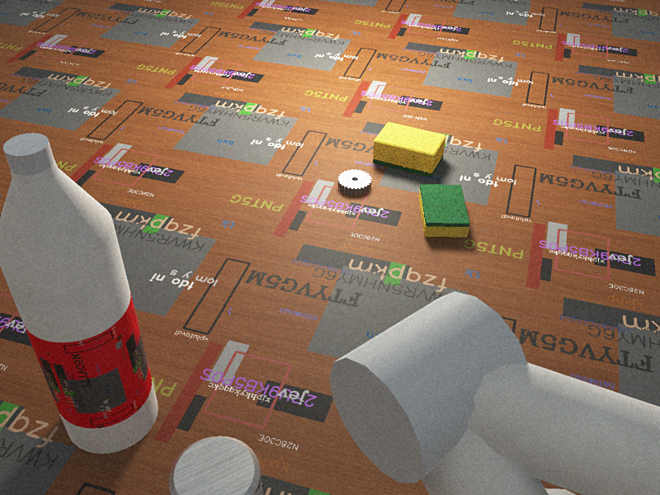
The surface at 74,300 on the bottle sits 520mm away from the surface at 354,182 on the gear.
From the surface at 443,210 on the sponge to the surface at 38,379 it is 524mm.
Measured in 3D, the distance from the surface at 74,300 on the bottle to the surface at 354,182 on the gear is 520mm.
